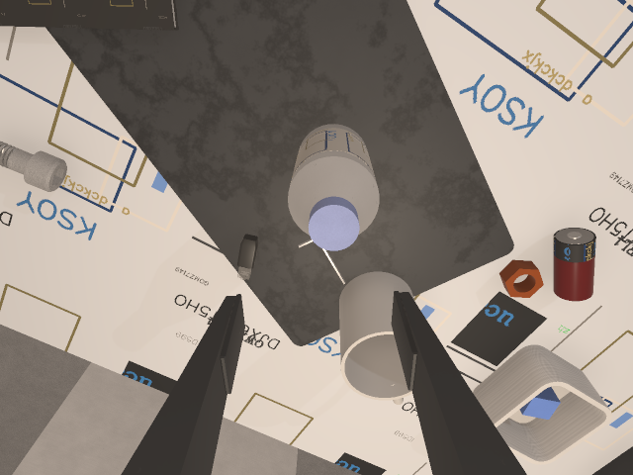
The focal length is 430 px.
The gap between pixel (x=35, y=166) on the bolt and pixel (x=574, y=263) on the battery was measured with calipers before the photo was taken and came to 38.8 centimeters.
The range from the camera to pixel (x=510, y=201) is 31.8 centimeters.
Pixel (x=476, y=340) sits 37.8 centimeters from the camera.
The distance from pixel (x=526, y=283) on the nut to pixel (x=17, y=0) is 40.5 centimeters.
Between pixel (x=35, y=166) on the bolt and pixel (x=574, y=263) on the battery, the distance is 38.8 centimeters.
